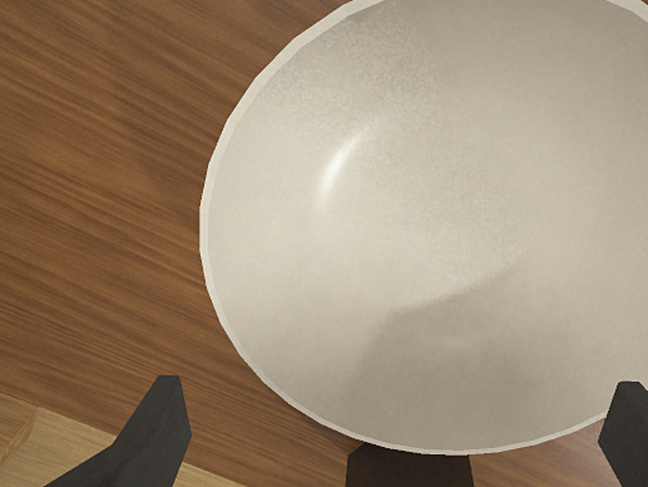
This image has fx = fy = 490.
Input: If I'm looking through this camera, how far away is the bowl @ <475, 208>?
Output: 20.3 cm
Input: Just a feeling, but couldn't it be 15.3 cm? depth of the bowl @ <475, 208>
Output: 20.3 cm
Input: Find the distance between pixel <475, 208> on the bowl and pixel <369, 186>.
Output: 4.6 cm
